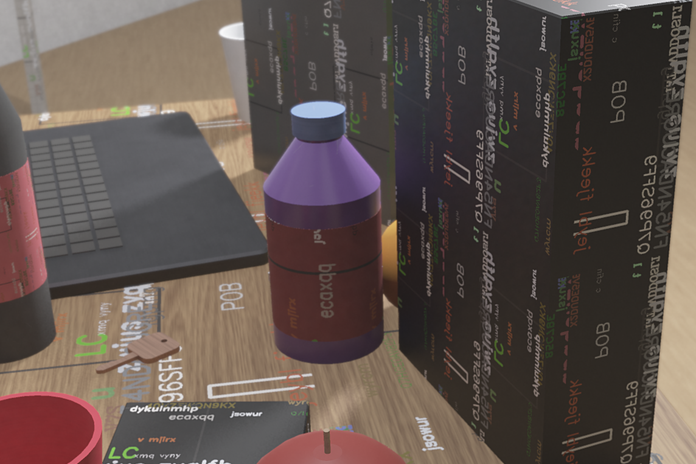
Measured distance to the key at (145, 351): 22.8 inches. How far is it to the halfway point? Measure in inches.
11.4 inches
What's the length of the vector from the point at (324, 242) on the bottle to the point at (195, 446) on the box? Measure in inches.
5.1 inches
